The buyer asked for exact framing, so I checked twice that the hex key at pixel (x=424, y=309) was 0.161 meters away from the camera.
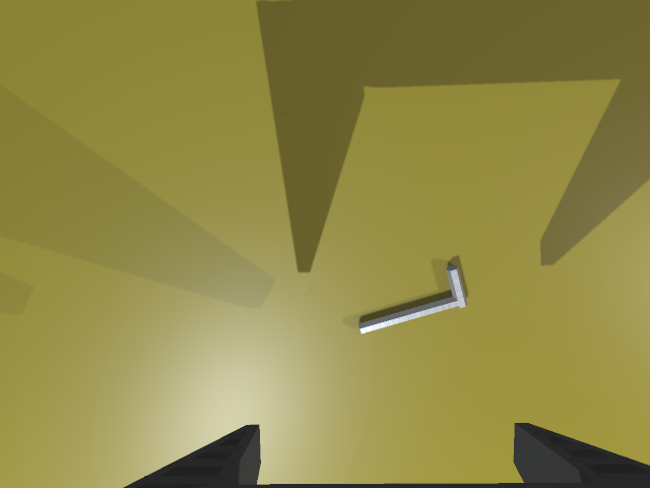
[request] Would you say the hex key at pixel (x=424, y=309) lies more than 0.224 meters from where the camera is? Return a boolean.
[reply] false
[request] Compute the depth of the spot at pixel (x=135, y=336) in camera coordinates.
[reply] Relative to the camera, the spot at pixel (x=135, y=336) sits at a depth of 0.169 meters.
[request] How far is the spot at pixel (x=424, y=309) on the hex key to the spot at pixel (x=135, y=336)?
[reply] The straight-line distance between the spot at pixel (x=424, y=309) on the hex key and the spot at pixel (x=135, y=336) is 0.11 meters.
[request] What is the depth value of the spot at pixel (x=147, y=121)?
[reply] The spot at pixel (x=147, y=121) has a depth from the camera of 0.142 meters.
